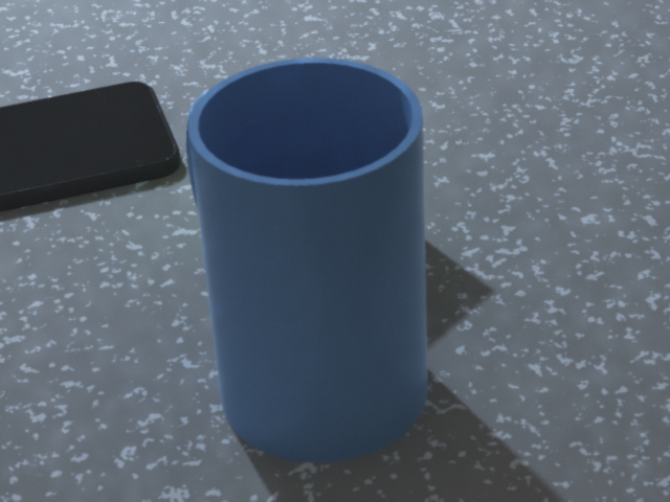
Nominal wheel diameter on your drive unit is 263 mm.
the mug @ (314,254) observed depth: 490 mm.
